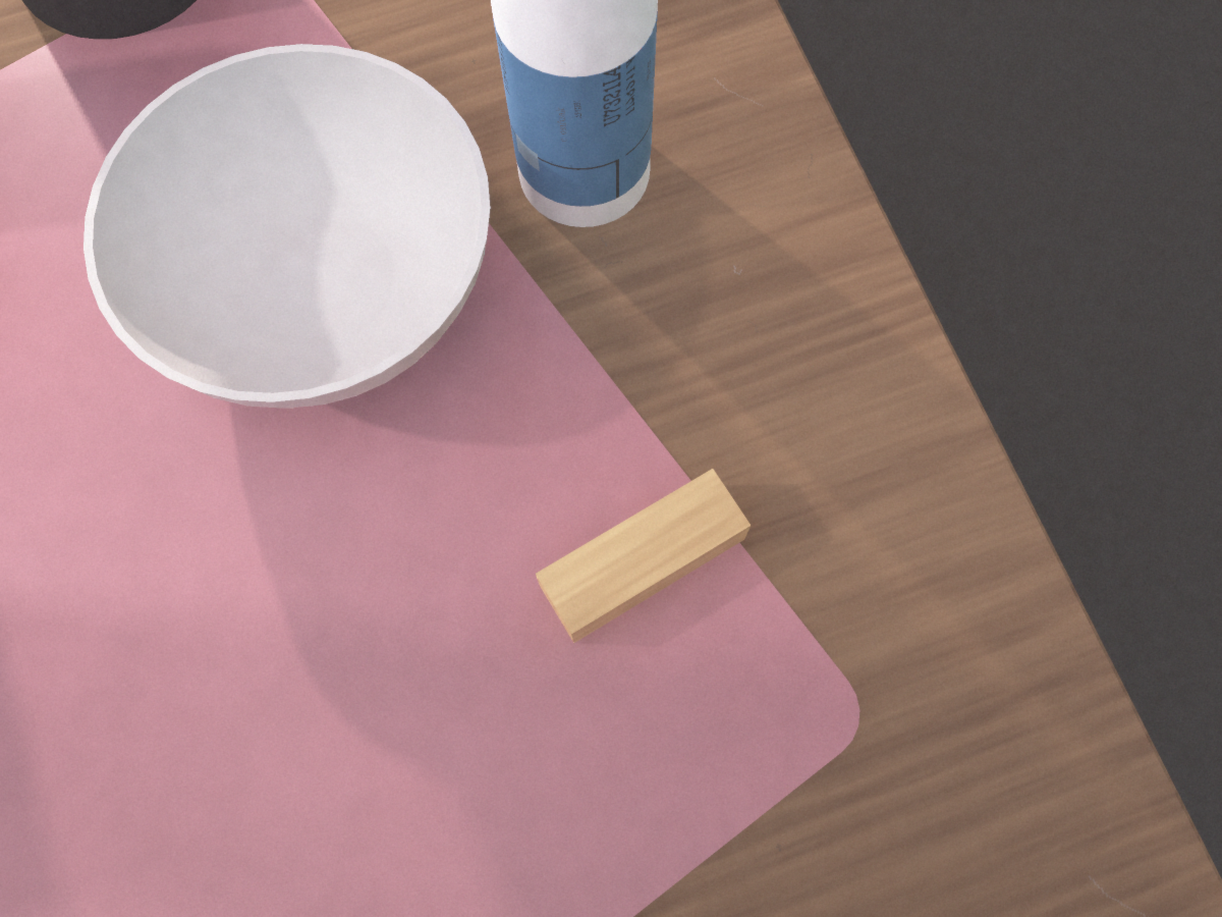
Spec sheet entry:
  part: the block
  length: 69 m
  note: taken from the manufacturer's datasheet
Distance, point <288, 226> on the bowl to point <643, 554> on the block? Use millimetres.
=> 188 mm.
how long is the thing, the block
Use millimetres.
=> 69 m can't be right. It looks like about 69 mm.
